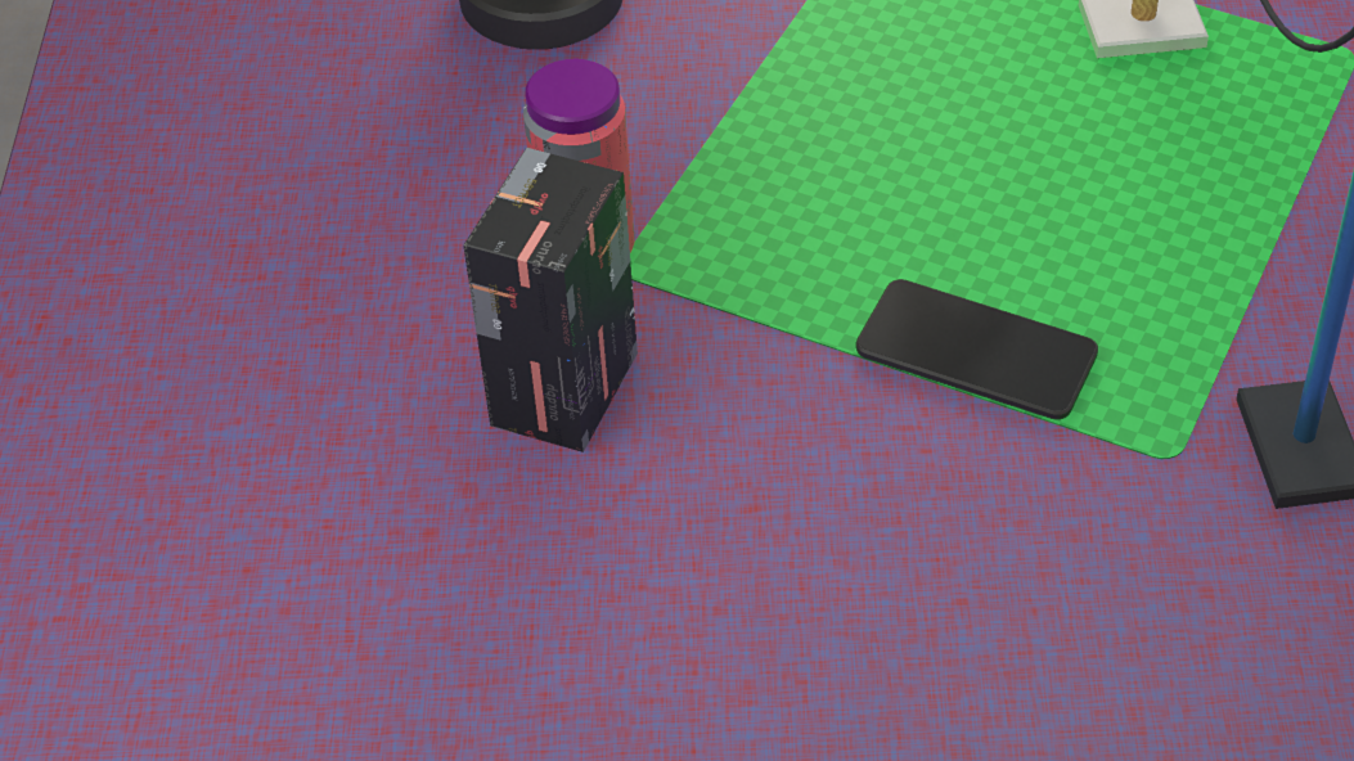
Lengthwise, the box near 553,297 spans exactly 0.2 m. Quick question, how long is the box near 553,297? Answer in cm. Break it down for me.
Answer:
Actual size ≈ 20.0 cm (your figure)
Answer: 20.0 cm
